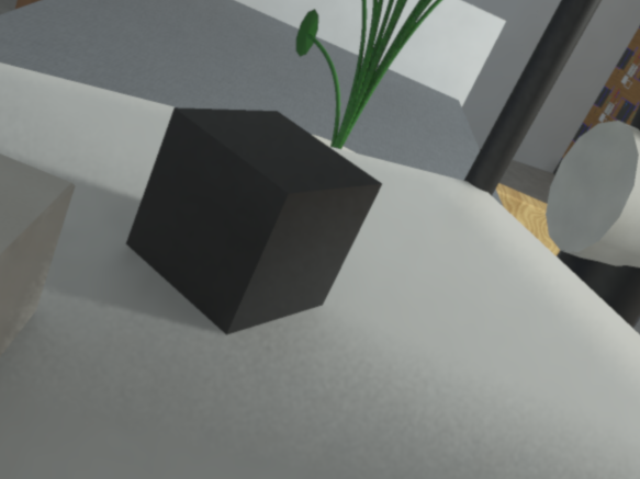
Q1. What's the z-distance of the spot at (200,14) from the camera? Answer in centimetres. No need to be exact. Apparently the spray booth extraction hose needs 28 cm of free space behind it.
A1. 133

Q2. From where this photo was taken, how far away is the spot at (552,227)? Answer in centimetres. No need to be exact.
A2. 58

